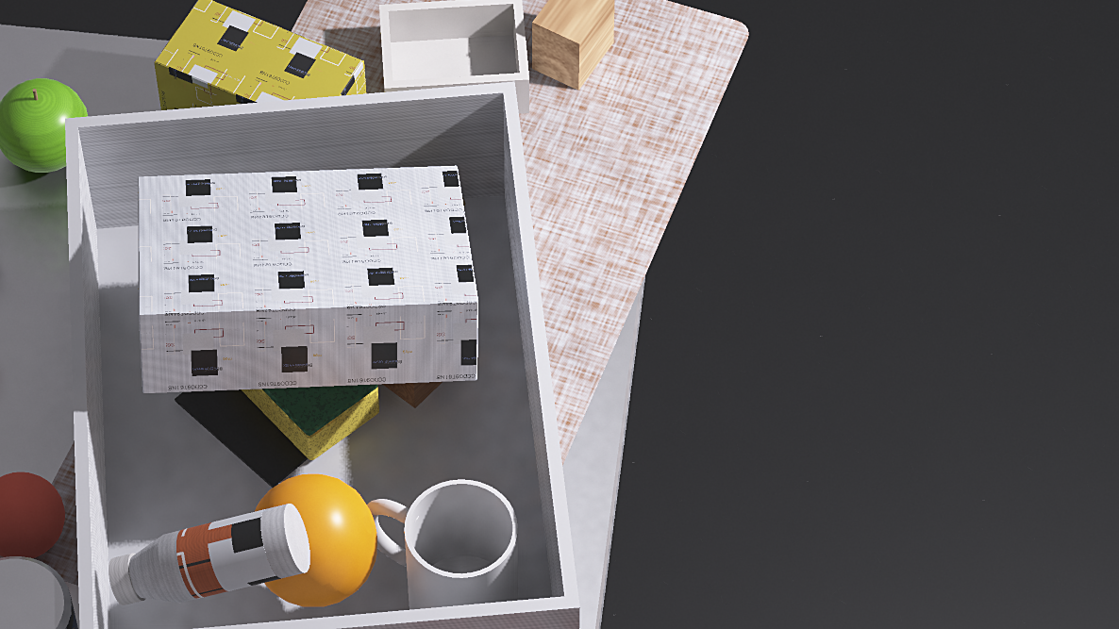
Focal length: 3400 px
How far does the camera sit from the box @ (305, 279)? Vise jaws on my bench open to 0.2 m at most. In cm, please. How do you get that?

Physical span ≈ 20.8 cm
Edge pixels: (139, 285), (473, 272)
Apparent span = sqrt((473 - 139)^2 + (285 - 272)^2) = 334 px
Distance from the camera = focal length * physical span / apparent span = 3400 * 20.8 / 334 = 211.7 cm
